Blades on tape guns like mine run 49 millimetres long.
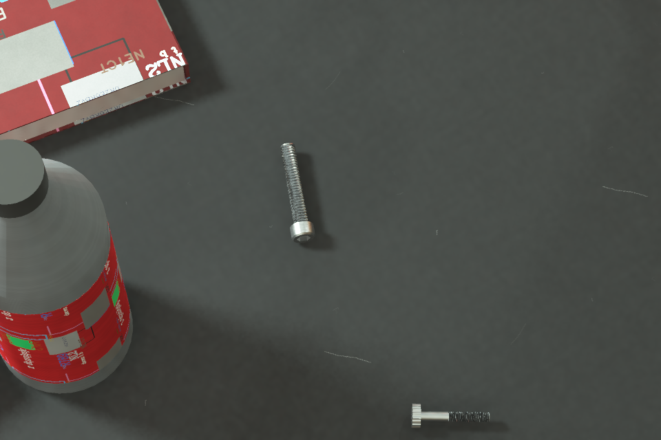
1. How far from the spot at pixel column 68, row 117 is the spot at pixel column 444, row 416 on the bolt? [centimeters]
25.7
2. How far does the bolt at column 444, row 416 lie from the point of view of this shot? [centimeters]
79.7
